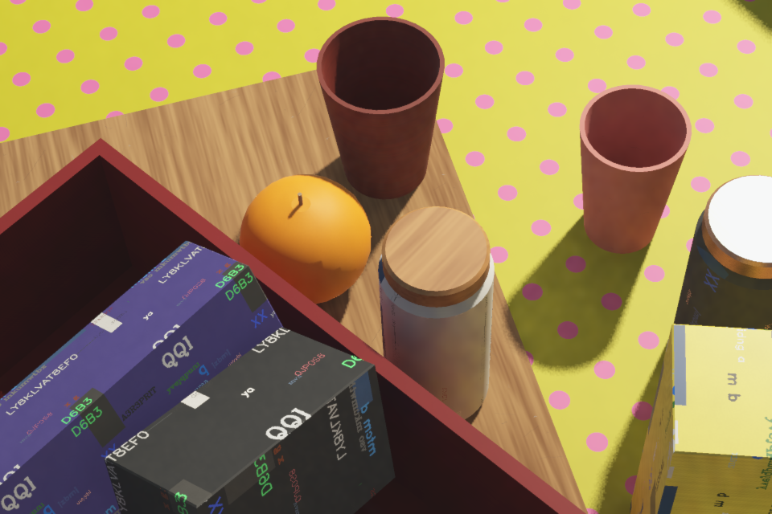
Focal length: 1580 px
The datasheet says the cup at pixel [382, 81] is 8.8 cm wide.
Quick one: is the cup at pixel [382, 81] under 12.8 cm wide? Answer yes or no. yes
